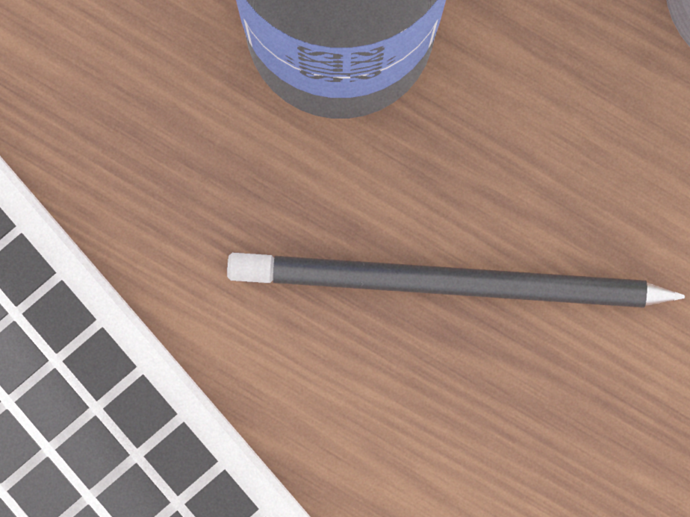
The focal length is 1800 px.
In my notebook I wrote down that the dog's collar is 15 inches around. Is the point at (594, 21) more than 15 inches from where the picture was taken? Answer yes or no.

yes

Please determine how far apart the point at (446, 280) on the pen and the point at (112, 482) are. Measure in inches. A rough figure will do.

approx. 5 inches

